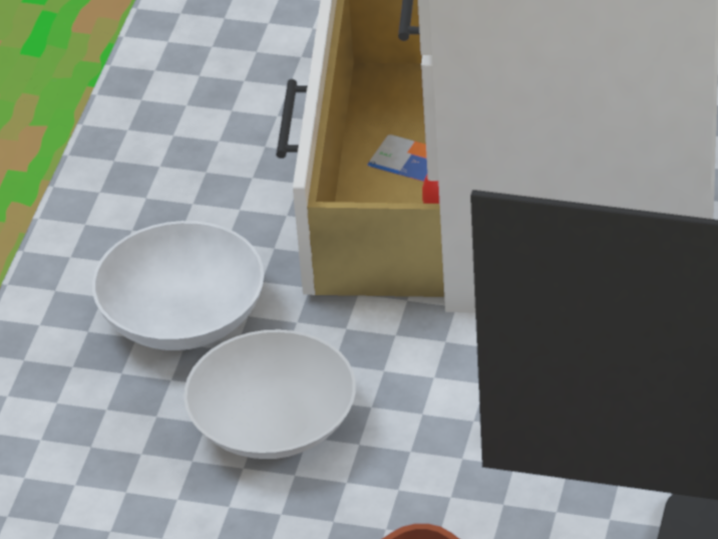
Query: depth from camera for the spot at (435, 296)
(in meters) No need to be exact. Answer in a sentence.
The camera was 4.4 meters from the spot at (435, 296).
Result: The spot at (435, 296) has a depth from the camera of 4.4 meters.
